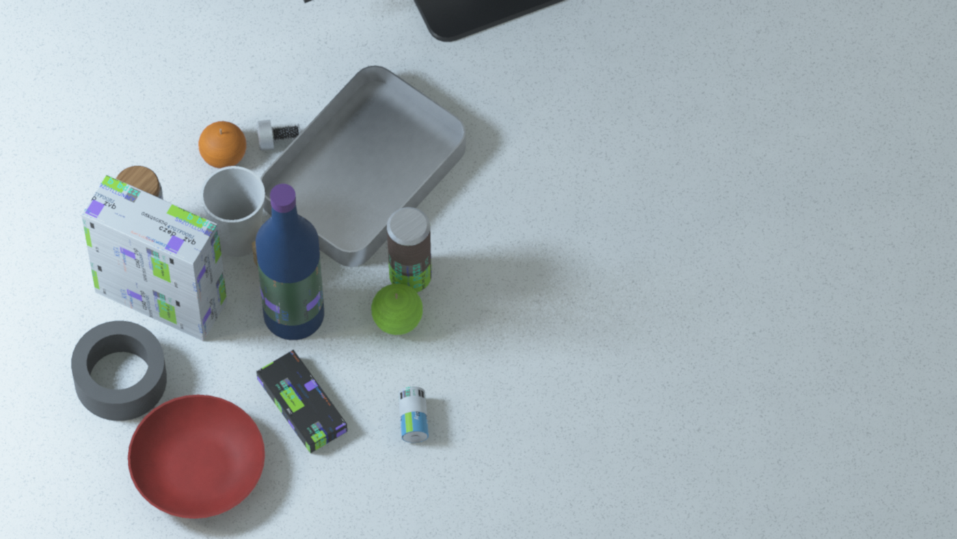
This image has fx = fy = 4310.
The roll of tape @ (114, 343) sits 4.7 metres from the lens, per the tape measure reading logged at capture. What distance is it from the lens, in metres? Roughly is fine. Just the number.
4.7
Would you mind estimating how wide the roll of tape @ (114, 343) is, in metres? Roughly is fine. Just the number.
0.1
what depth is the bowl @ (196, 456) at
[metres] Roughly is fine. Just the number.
4.7
